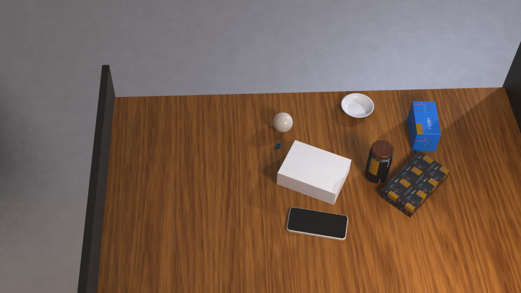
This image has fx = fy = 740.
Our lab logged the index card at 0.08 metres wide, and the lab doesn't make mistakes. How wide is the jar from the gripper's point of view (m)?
0.06 metres
